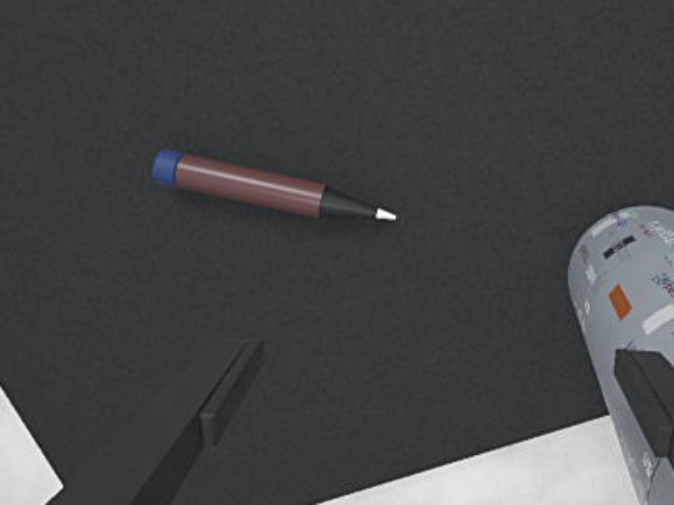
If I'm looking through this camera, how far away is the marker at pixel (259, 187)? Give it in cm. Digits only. 24
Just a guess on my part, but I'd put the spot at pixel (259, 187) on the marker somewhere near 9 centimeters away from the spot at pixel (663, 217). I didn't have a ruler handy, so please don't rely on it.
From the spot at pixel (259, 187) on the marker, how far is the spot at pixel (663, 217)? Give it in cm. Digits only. 14.1
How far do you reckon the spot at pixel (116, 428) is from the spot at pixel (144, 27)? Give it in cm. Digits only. 16.7
